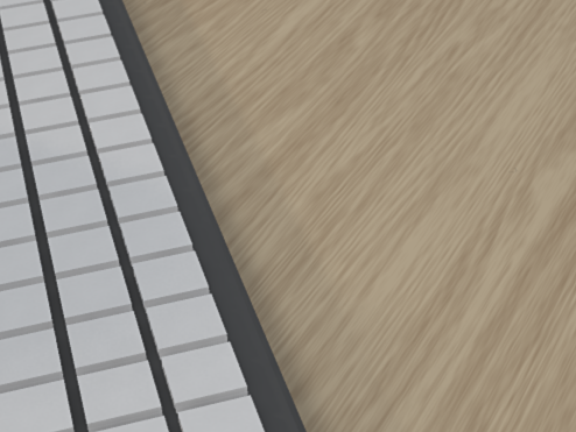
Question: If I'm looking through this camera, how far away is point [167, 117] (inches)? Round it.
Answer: 15 inches

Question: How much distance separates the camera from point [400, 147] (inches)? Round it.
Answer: 15 inches

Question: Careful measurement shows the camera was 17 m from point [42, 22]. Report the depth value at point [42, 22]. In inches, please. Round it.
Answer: It looks closer to 17 inches, so I'd double-check that 17 m.

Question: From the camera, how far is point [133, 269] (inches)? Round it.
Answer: 12 inches

